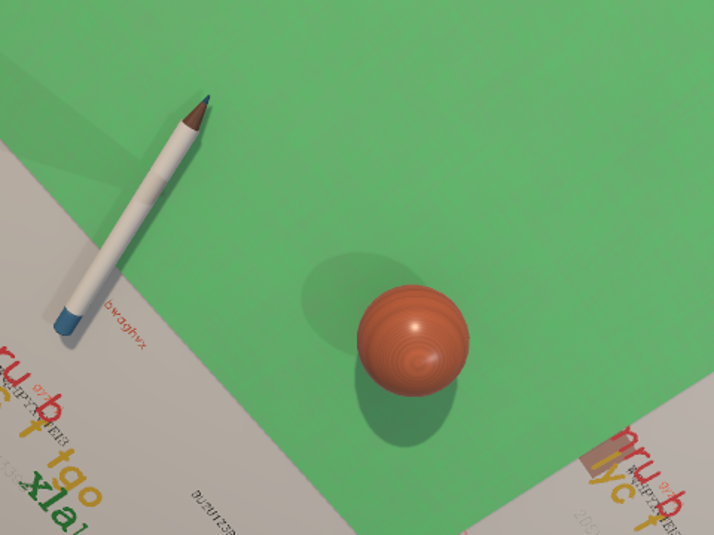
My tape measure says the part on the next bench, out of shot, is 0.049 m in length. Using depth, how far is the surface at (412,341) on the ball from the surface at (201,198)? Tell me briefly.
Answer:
roughly 0.093 m
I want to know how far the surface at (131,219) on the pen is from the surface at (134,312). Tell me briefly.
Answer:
Looks like 0.04 m.
